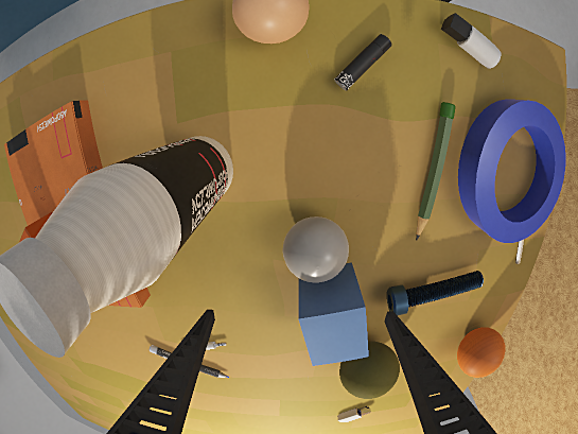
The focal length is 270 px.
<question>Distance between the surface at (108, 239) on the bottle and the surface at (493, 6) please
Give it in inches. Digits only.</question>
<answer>55.2</answer>
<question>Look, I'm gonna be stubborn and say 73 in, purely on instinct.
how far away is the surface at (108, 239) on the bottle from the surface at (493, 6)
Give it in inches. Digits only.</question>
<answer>55.2</answer>
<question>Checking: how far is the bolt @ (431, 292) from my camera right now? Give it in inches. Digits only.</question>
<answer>7.5</answer>
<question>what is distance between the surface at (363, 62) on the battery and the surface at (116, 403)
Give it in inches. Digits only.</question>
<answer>25.2</answer>
